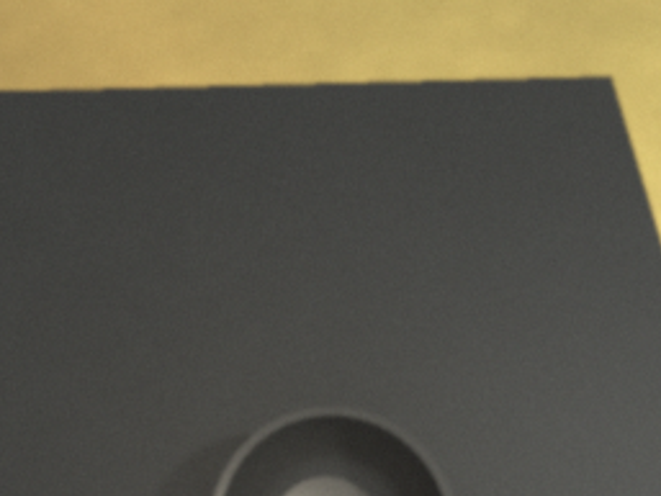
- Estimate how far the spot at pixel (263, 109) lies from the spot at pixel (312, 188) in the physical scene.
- 50 mm
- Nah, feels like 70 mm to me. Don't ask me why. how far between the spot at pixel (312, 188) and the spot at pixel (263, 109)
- 50 mm
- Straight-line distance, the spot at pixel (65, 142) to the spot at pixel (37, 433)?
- 138 mm
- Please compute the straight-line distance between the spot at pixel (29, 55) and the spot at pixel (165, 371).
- 182 mm
